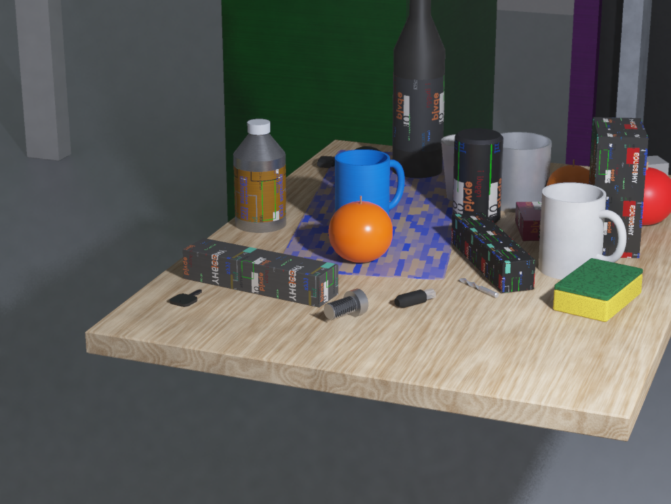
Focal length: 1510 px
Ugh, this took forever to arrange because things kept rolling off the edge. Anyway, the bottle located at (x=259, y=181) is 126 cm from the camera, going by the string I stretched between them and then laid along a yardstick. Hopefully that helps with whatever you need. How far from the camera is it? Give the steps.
Distance: about 126.0 cm (from the question)
So the depth is 126.0 cm.
